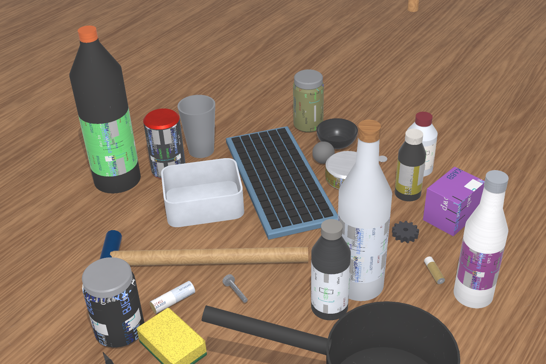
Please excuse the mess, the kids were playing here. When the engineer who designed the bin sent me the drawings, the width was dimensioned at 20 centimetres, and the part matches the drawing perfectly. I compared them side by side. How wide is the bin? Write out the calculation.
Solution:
Actual size = 20.0 cm (from the question)
So the width is 20.0 cm.
